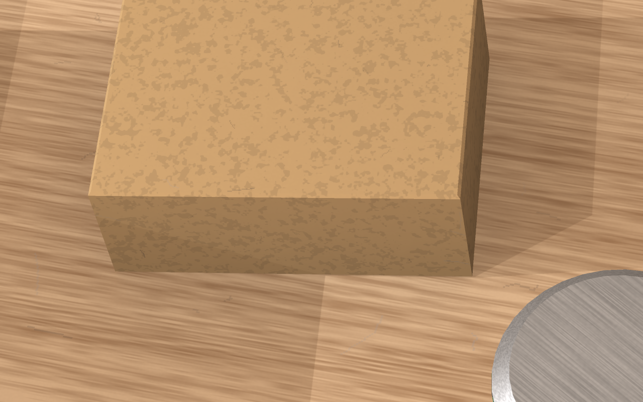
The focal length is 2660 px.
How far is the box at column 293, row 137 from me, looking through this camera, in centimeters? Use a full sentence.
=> In camera coordinates, the box at column 293, row 137 has a depth of 71.2 cm.
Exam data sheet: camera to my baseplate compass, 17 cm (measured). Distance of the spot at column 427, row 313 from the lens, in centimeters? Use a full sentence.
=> Along the camera's viewing axis, the spot at column 427, row 313 is 72.2 cm out.
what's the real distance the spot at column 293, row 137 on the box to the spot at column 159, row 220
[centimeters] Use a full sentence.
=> The spot at column 293, row 137 on the box and the spot at column 159, row 220 are 4.3 cm apart.
